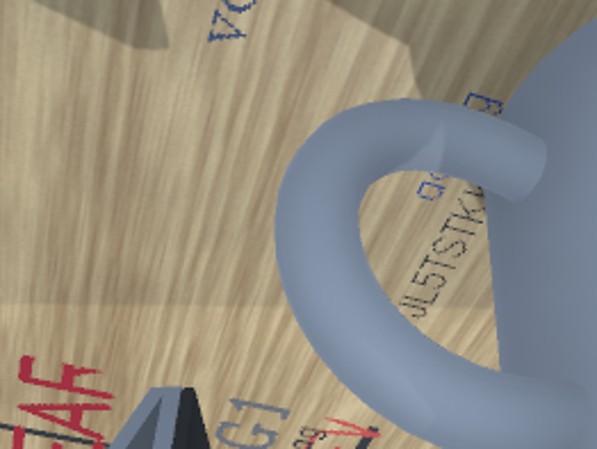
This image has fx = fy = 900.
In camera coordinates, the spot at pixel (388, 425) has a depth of 22 cm.
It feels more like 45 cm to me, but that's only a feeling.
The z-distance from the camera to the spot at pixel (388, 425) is 22 cm.
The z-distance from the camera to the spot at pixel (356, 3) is 14 cm.
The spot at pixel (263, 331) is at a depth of 19 cm.
